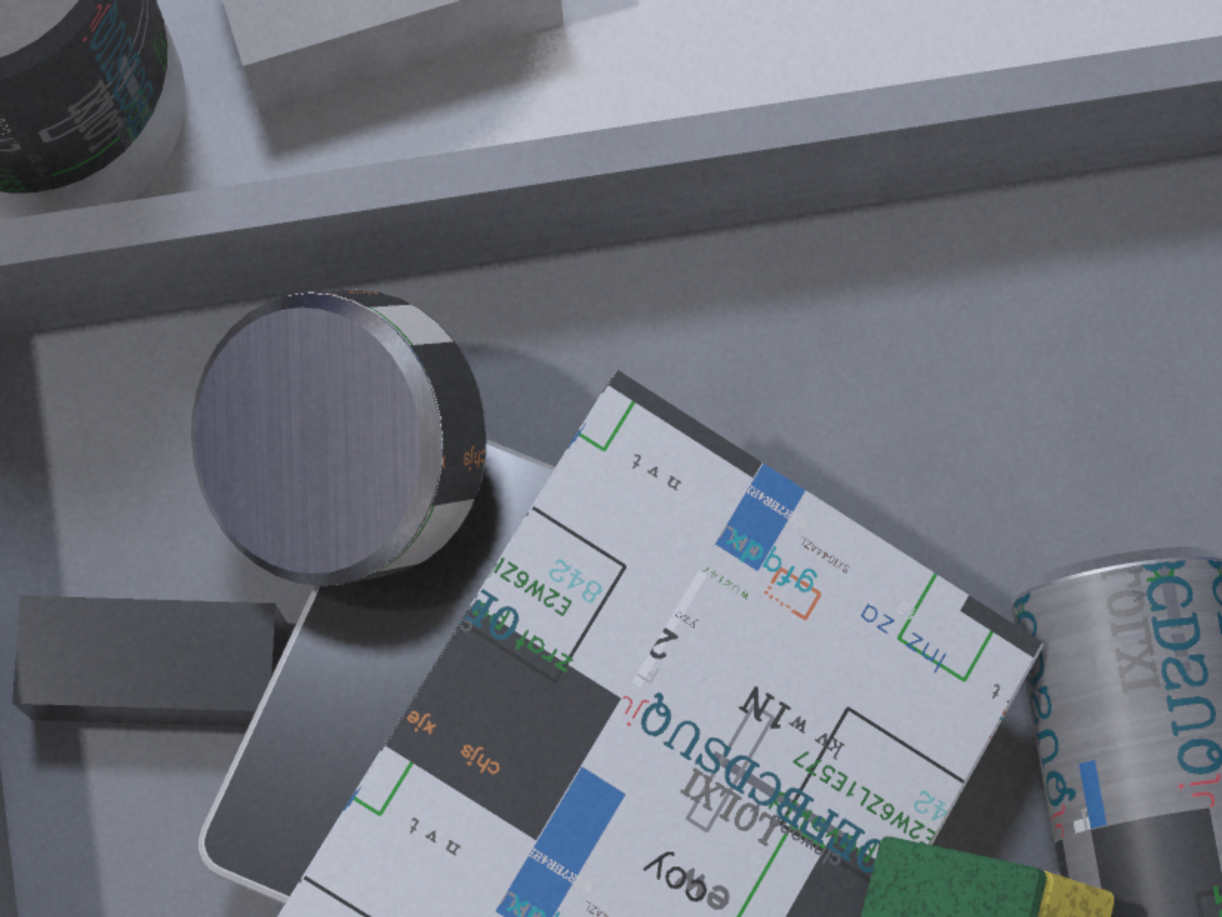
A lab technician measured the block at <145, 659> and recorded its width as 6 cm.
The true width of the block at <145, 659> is 6 cm.
